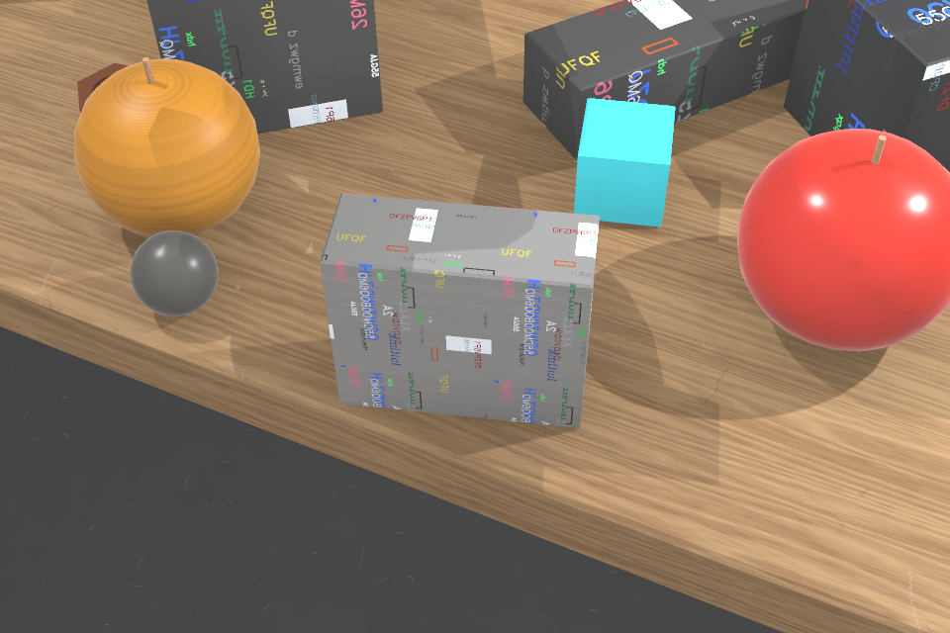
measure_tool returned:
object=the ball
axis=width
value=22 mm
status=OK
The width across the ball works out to 22 mm.
